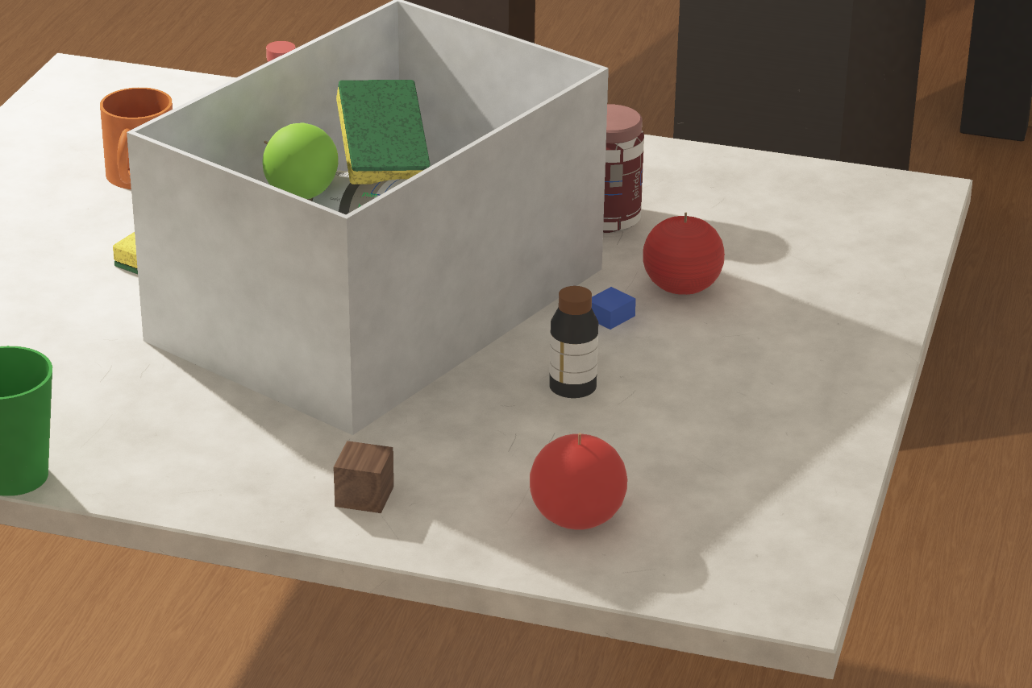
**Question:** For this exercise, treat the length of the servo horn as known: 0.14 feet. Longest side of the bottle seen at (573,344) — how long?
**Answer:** It's about 0.3 feet long.

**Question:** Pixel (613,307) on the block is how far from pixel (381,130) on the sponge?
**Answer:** roughly 0.9 feet

